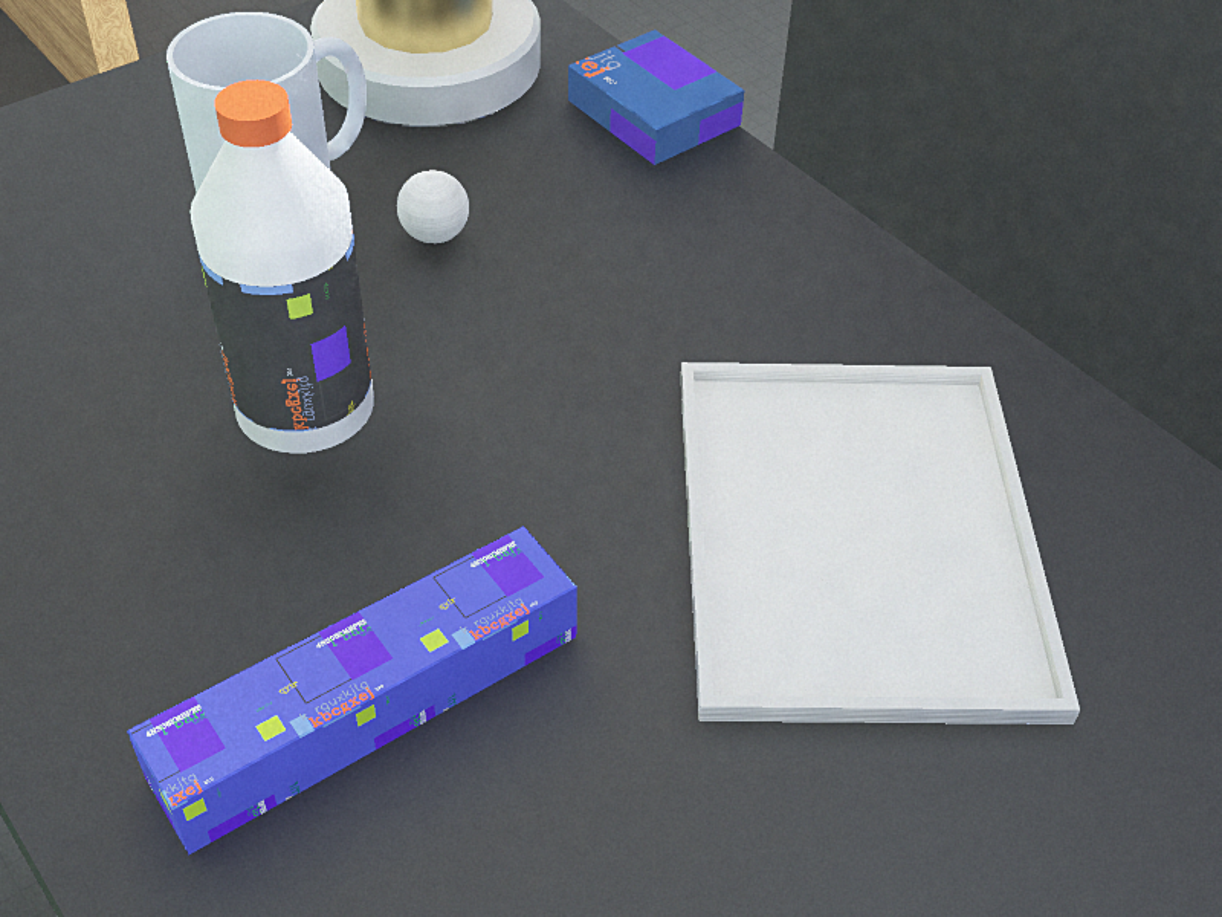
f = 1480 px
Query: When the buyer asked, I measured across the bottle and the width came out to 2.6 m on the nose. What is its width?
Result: Roughly 2.6 in. The 2.6 m figure must have the wrong number or unit.
